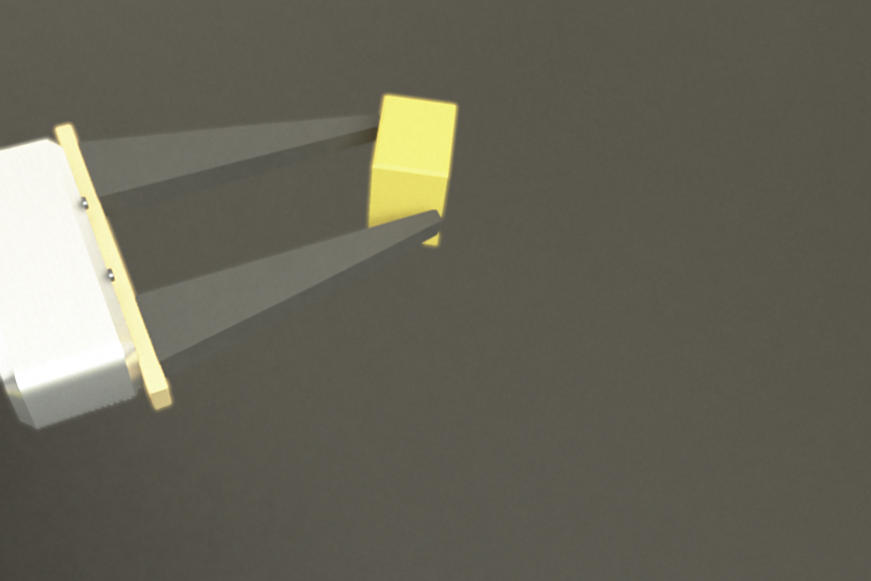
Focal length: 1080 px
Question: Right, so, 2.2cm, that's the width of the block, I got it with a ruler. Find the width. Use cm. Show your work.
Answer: Physical size ≈ 2.2 cm (as stated)
There's nothing to calculate: the width is 2.2 cm.
